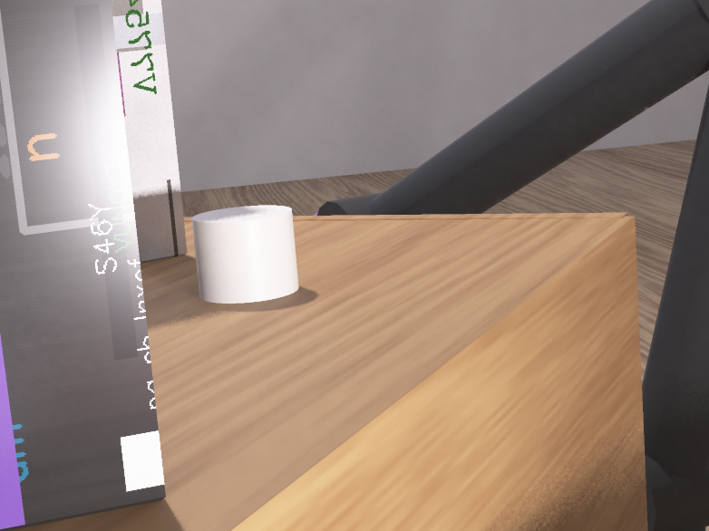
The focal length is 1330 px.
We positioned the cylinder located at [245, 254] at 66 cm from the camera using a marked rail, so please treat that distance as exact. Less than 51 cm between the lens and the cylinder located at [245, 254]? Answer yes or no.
no
